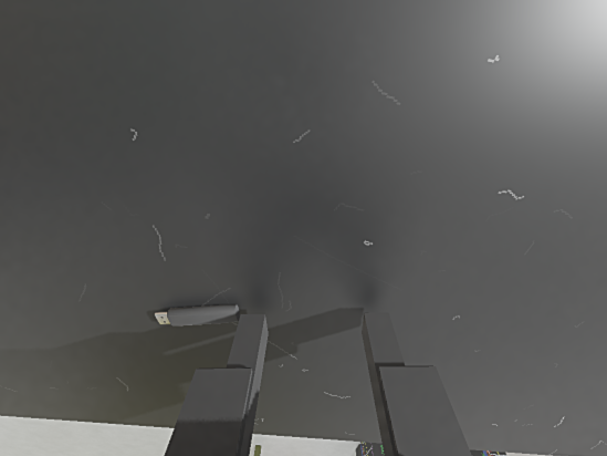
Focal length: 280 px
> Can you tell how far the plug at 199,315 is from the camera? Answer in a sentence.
The plug at 199,315 sits 13.6 centimetres from the camera.
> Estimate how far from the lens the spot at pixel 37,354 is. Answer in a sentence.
Measured from the camera, the spot at pixel 37,354 is 16.5 centimetres away.
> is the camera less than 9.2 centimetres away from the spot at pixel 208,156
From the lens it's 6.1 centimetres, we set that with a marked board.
yes
